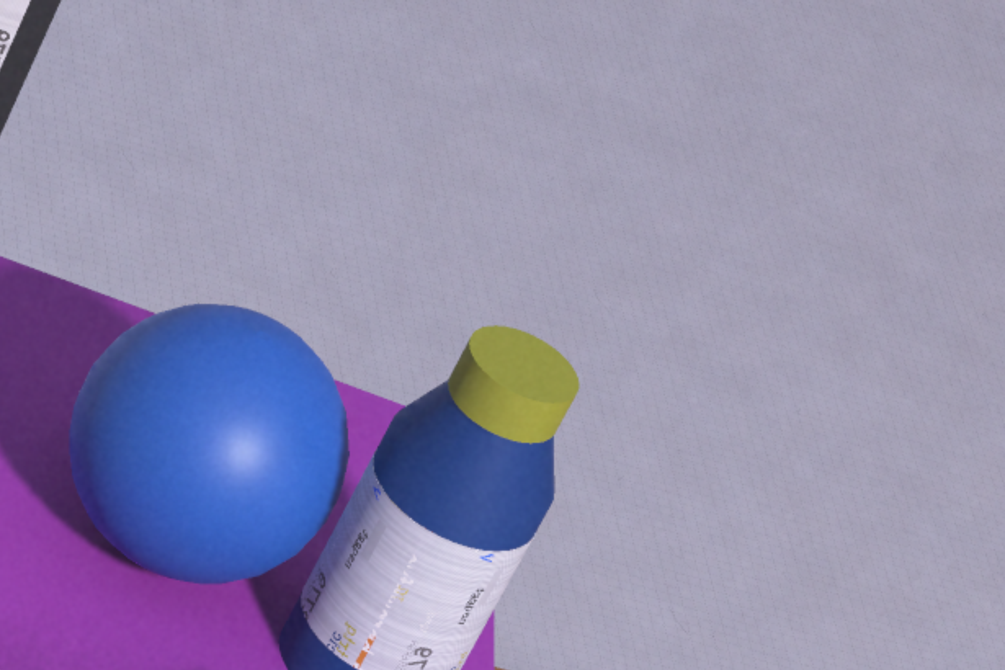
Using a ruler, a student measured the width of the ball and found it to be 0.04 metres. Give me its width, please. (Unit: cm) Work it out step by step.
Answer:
True span = 4.0 cm (your figure)
No estimate is needed, so the answer is 4.0 cm.
